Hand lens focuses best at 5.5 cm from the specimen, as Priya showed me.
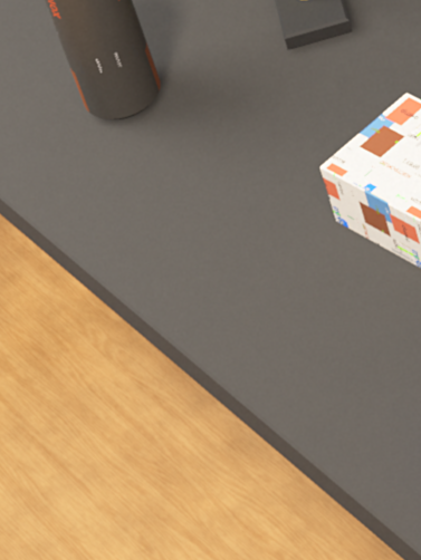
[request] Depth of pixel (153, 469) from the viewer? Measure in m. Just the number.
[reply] 2.92
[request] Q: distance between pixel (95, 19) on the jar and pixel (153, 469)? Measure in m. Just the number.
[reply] 1.01
